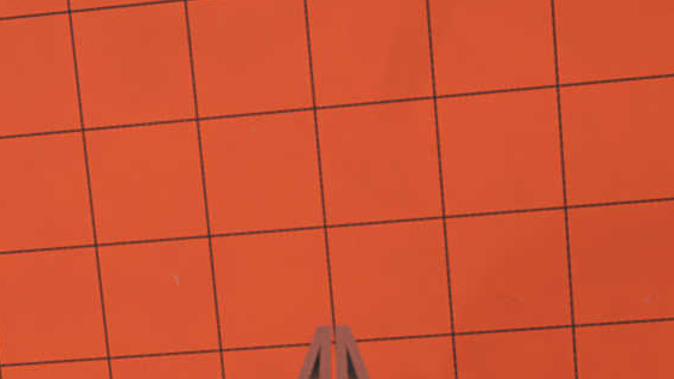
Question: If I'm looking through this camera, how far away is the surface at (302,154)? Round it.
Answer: 14 centimetres

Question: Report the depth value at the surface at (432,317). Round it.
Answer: 14 centimetres

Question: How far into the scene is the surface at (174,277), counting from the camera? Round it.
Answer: 14 centimetres

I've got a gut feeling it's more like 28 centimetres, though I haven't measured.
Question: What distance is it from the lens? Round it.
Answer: 14 centimetres

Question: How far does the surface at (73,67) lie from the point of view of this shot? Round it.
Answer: 14 centimetres

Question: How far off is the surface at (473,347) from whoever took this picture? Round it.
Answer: 14 centimetres

